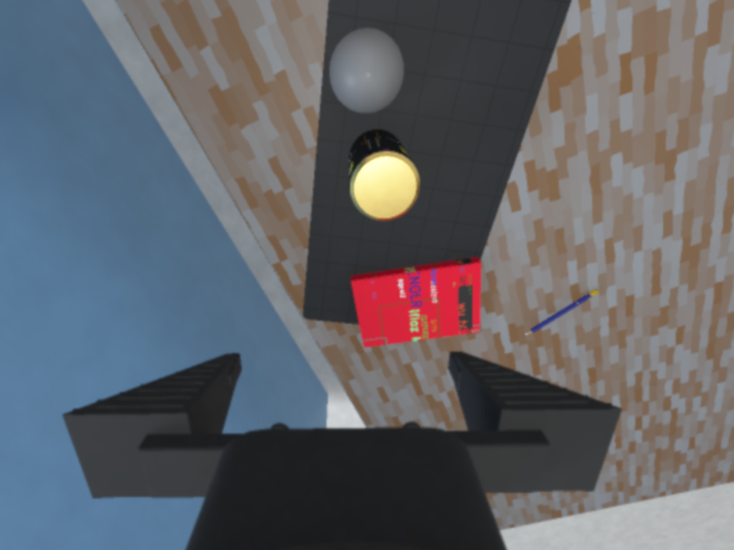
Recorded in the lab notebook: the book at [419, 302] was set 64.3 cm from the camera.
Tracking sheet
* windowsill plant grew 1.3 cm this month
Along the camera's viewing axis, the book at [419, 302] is 64.3 cm out.
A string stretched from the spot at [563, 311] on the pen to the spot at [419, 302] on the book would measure 25.9 cm.
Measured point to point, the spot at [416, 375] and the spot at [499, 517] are 59.8 cm apart.
